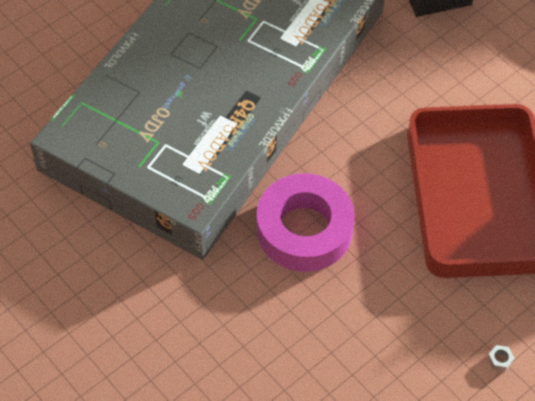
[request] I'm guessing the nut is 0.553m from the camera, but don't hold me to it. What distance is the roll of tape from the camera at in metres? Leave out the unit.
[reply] 0.73
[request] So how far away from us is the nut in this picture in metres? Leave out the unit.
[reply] 0.711
